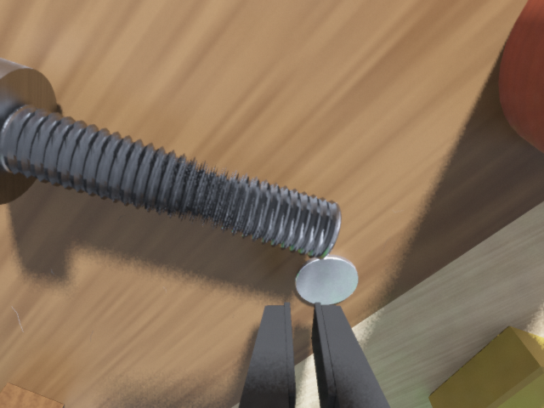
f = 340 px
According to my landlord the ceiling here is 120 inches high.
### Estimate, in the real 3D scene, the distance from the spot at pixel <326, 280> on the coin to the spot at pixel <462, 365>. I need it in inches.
roughly 3.2 inches

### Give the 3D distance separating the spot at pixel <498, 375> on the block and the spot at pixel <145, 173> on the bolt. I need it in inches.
roughly 5.6 inches

